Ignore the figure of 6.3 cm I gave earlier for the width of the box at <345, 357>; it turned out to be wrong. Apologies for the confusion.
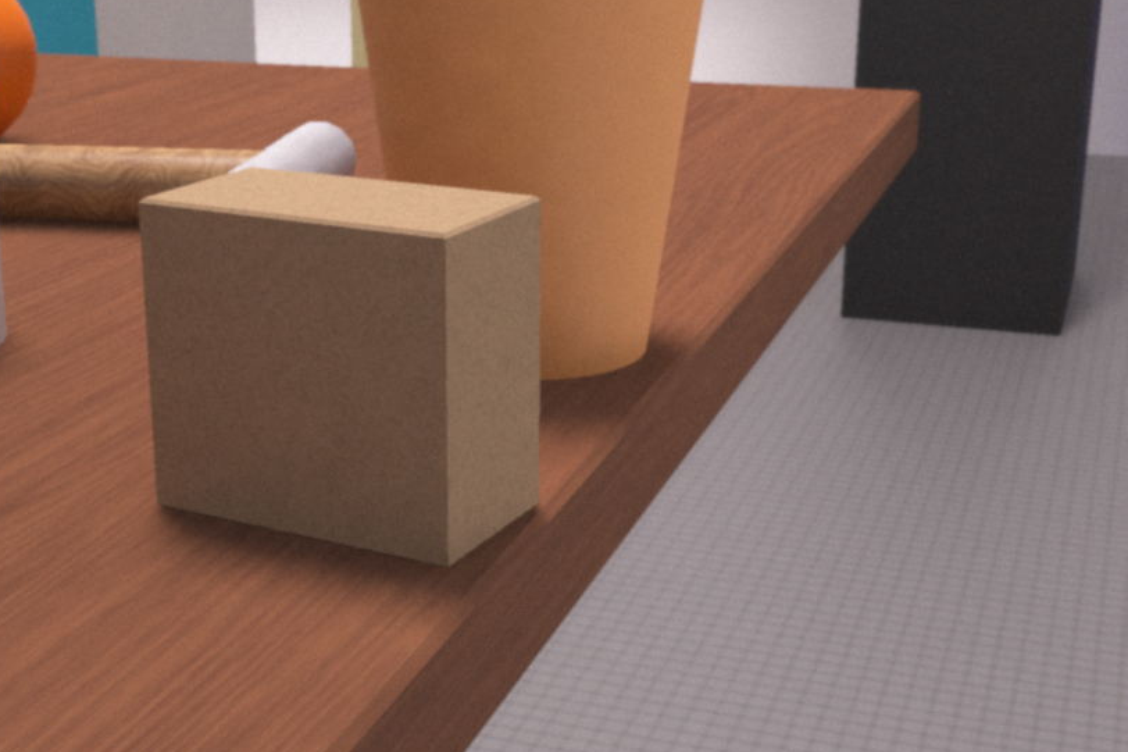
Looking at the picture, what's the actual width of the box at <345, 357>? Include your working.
Distance ≈ 35.5 cm
Edges: (149, 365), (537, 369)
Span in the image = √((537 − 149)² + (369 − 365)²) = 388 px
Focal length ≈ 1830 px
Actual span = distance × span in the image ÷ focal length = 35.5 × 388 ÷ 1830 = 7.5 cm
